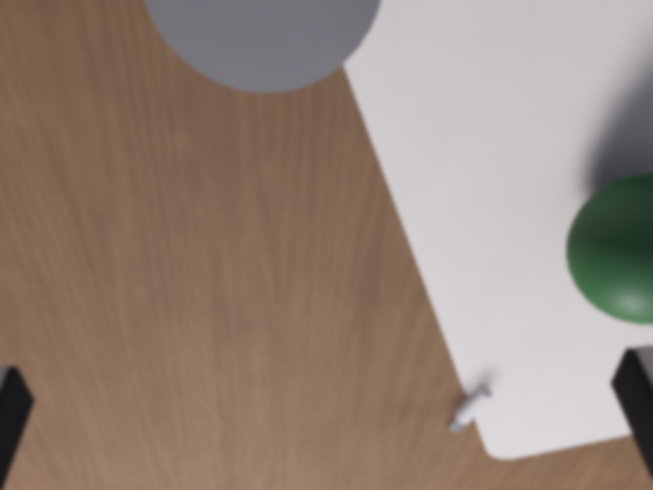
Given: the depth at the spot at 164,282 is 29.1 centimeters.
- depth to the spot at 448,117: 24.1 centimeters.
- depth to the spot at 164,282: 29.1 centimeters.
